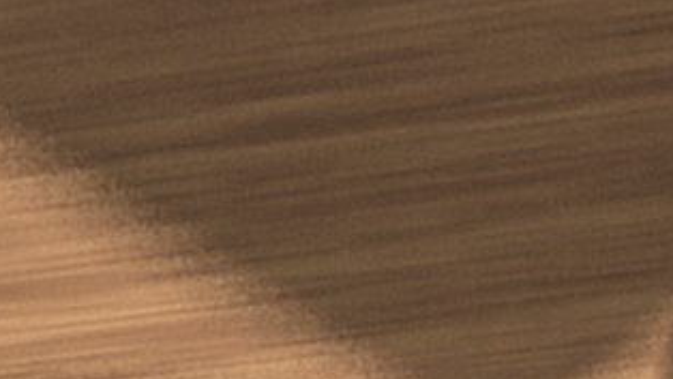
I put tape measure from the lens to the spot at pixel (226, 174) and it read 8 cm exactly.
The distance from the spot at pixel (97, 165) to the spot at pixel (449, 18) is 4 cm.
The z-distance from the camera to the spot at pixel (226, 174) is 8 cm.
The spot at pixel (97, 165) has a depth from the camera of 8 cm.
